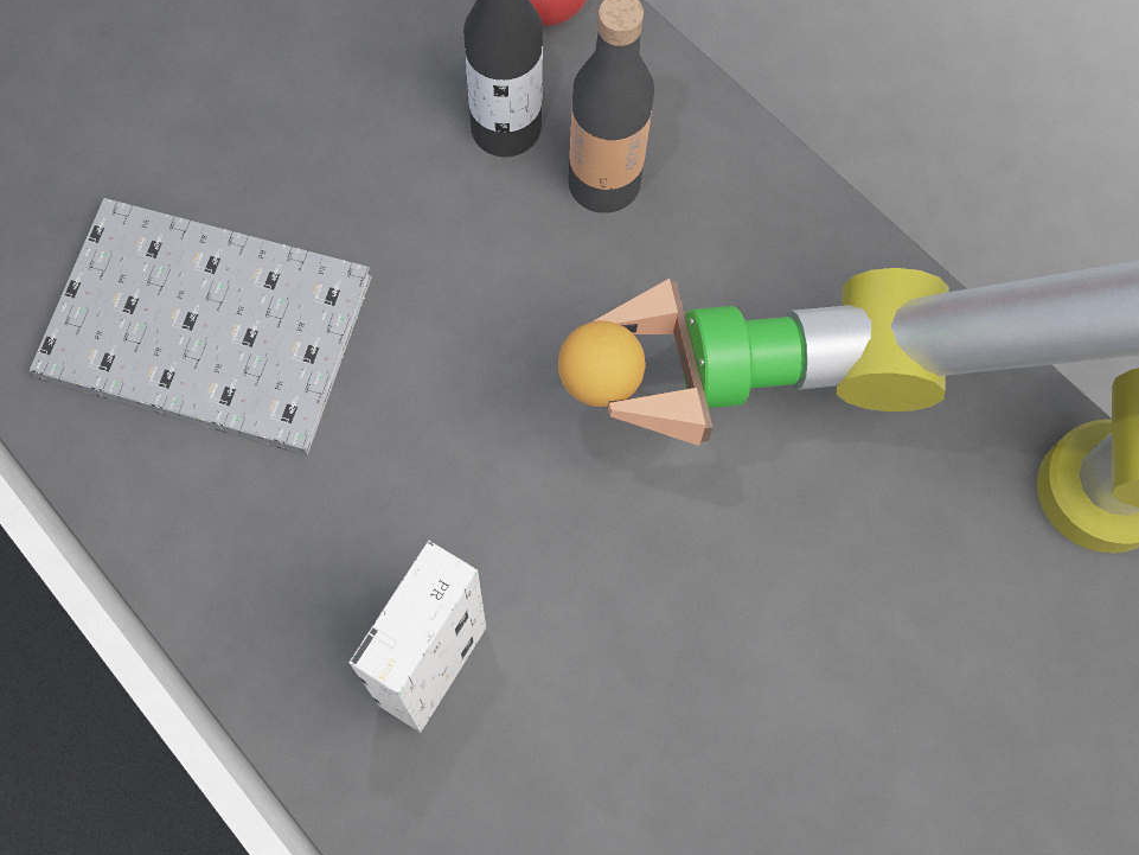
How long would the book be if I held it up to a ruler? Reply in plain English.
The longest visible dimension of the book is 240 mm.

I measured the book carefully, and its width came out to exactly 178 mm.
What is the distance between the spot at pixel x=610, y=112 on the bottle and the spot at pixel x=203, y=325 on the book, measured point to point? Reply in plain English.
Going straight from the spot at pixel x=610, y=112 on the bottle to the spot at pixel x=203, y=325 on the book covers 395 mm.

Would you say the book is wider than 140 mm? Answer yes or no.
yes

